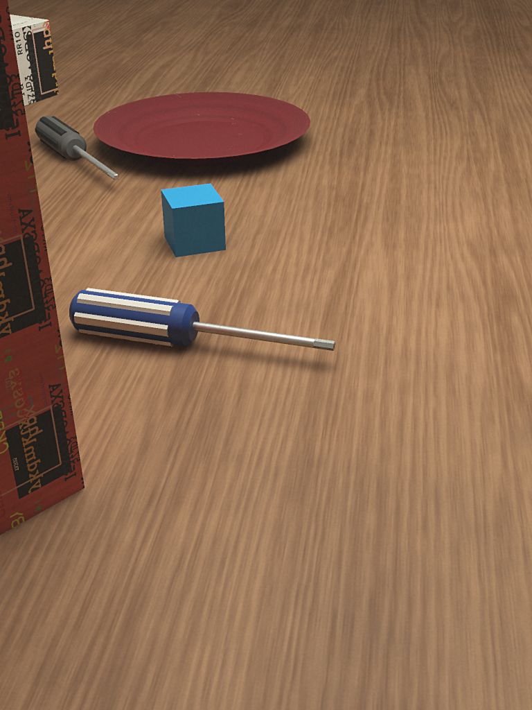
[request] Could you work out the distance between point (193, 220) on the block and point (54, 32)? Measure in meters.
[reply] 0.67
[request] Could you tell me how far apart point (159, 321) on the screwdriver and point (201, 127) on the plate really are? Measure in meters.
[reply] 0.352
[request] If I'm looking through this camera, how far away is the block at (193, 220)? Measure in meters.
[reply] 0.522
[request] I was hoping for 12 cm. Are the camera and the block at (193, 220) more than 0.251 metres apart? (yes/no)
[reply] Yes.
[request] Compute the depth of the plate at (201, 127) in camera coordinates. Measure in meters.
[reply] 0.735
